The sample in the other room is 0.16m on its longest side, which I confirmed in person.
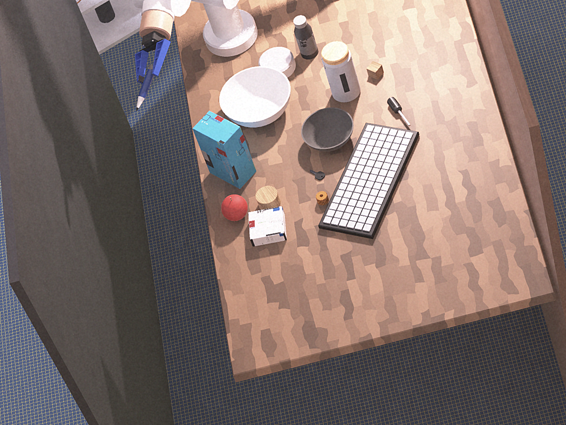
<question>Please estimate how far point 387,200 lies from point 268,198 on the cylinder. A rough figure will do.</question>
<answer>0.3m</answer>
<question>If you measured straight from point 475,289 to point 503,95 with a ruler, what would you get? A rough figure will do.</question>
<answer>0.4m</answer>
